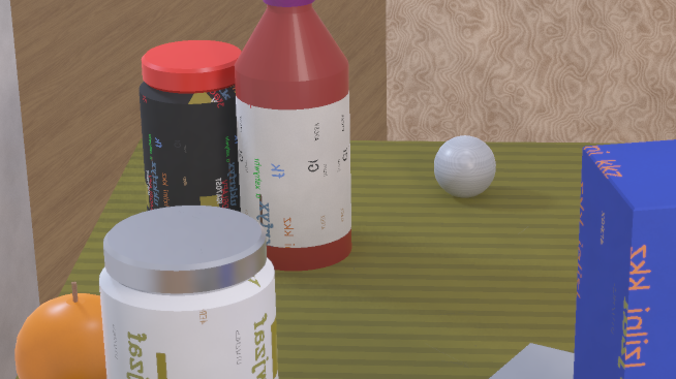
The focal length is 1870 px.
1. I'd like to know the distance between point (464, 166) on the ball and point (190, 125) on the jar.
184 mm
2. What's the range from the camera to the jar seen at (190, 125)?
1109 mm
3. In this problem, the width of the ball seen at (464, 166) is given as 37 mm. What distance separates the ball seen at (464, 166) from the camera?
1134 mm
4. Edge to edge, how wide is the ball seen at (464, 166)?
37 mm
